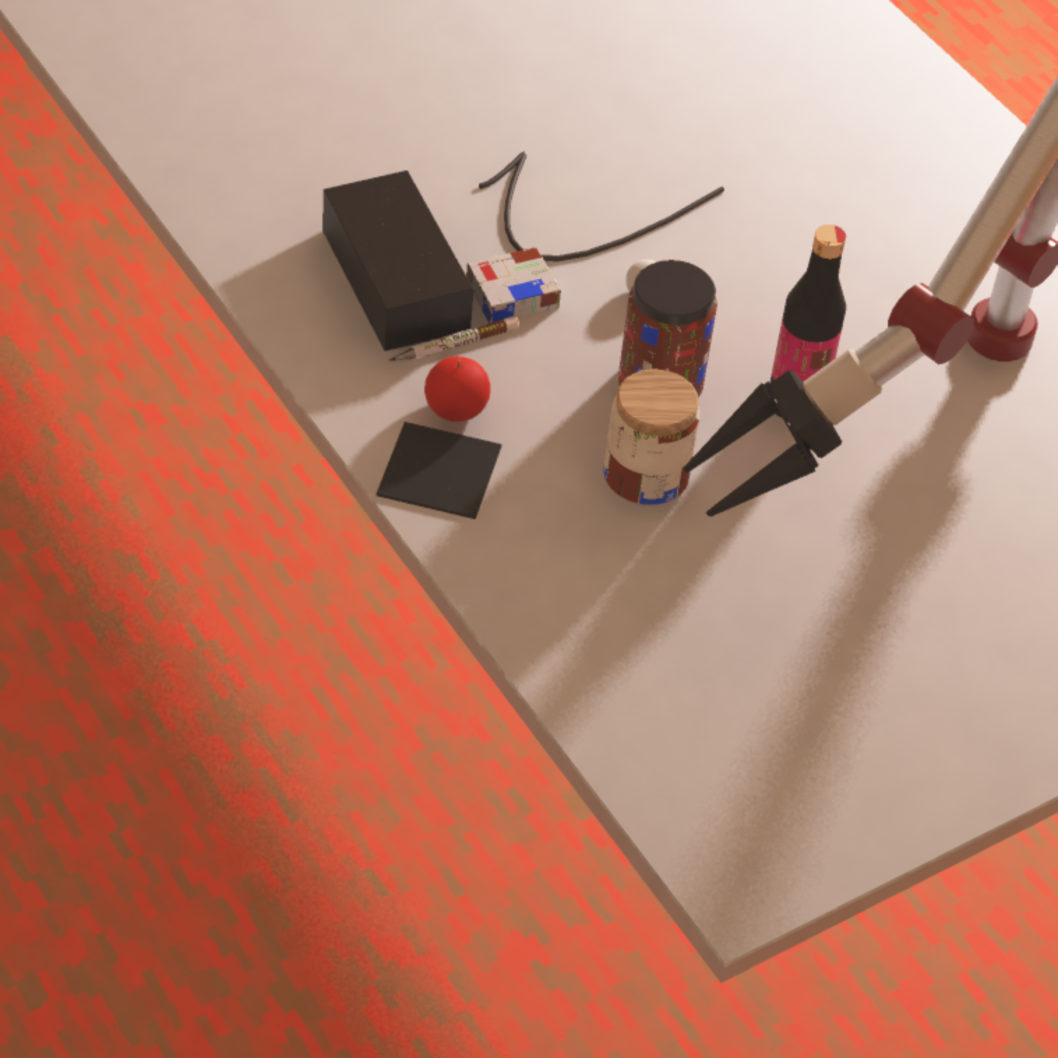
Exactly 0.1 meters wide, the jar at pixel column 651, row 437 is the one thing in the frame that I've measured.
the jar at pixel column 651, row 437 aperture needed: 0.1 meters
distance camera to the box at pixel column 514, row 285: 3.45 meters
